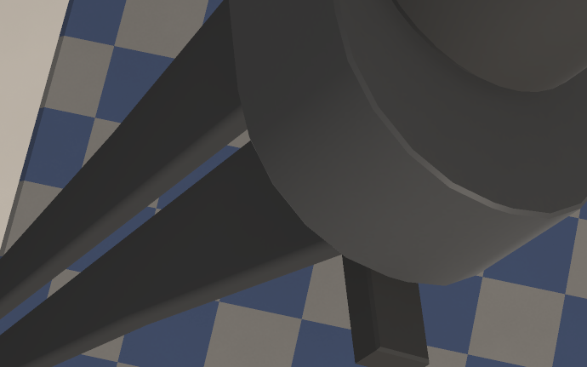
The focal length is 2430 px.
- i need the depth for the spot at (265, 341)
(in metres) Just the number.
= 0.792
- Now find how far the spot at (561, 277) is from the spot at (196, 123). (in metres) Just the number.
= 0.4
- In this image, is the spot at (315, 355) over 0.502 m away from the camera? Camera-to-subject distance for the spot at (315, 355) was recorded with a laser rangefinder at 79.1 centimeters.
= yes
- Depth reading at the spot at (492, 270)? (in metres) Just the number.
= 0.805
